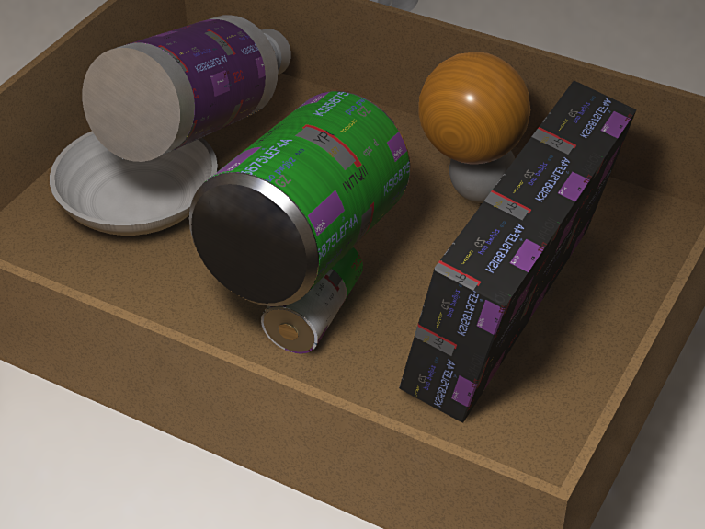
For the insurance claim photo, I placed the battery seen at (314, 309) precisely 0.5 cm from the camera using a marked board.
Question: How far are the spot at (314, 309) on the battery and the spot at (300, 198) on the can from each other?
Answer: ~8.1 cm

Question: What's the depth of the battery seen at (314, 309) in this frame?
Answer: That 0.5 cm doesn't fit this picture. I'd estimate 70.2 cm.

